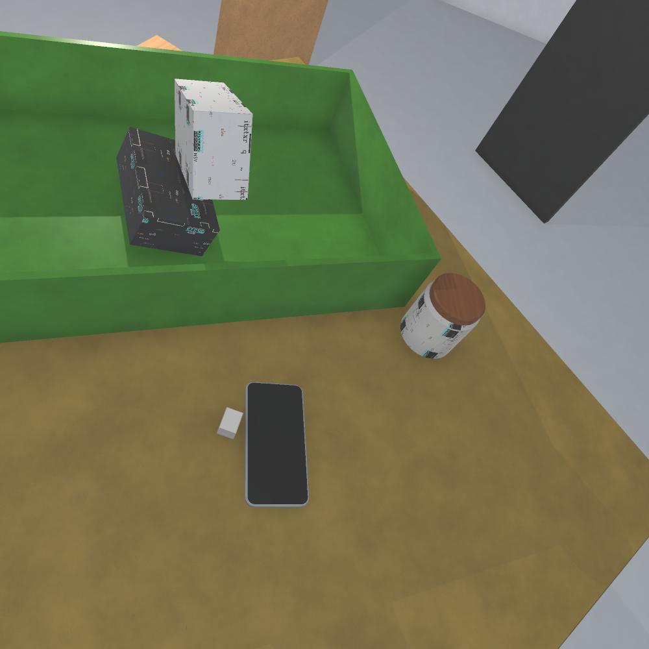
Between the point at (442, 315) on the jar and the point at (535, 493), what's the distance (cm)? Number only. 27.1
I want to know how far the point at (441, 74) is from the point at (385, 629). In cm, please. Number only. 280.2
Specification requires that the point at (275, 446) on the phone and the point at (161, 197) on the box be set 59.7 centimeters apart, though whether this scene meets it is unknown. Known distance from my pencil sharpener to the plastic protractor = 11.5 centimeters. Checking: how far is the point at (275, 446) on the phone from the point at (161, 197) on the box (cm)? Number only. 34.6
